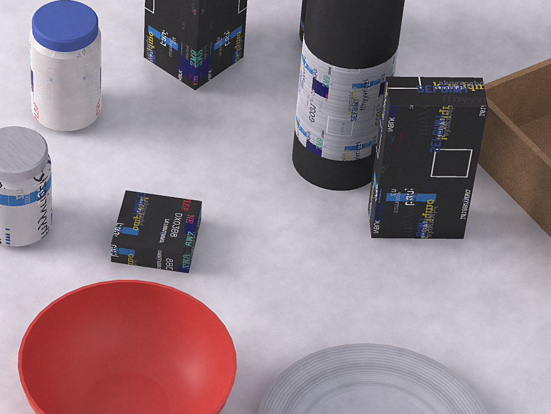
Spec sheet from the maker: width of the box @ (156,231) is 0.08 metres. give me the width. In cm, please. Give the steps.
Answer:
Actual size ~ 8.0 cm (from the question)
There's nothing to calculate: the width is 8.0 cm.
